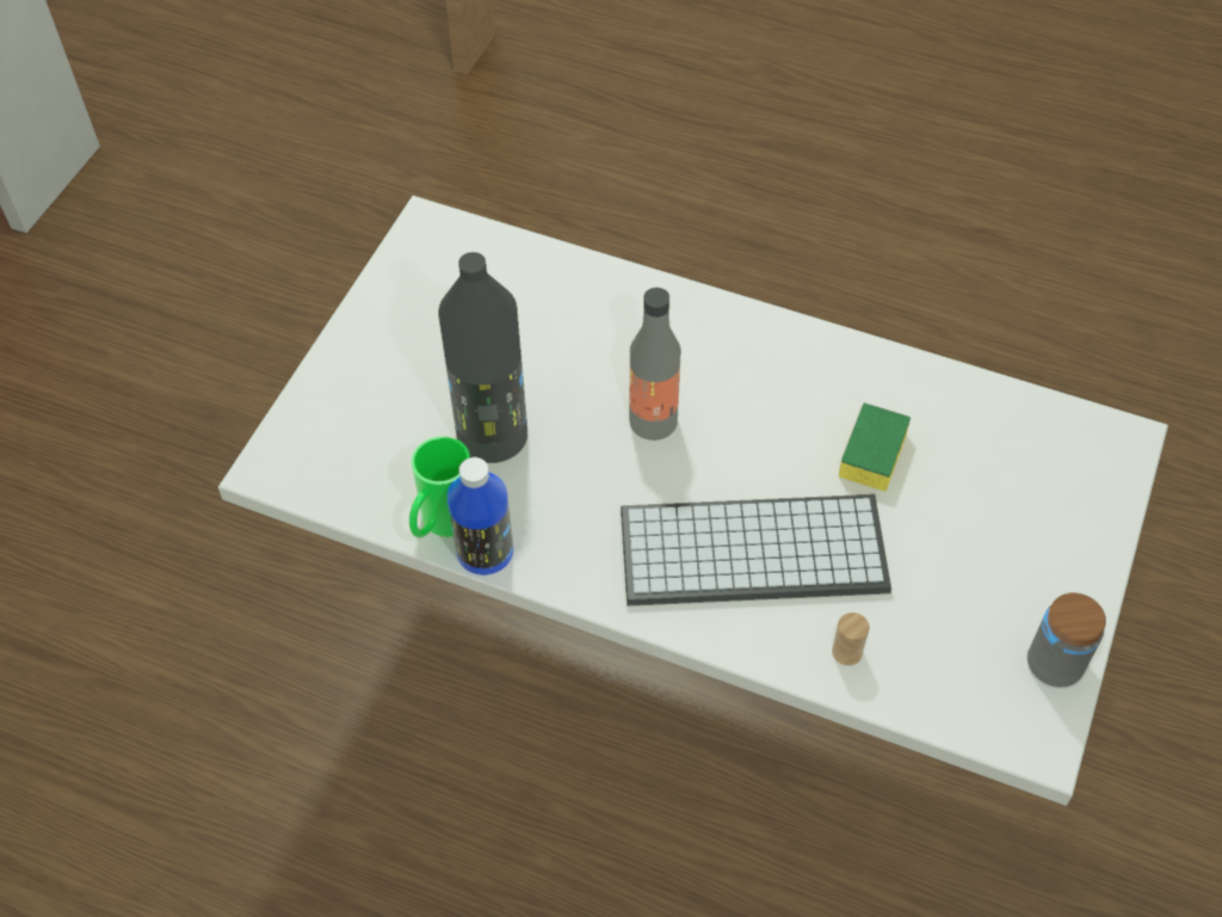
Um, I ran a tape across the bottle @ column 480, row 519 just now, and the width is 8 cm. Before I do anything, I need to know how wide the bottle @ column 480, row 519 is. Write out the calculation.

Real size = 8.0 cm (from the question)
Answer: 8.0 cm
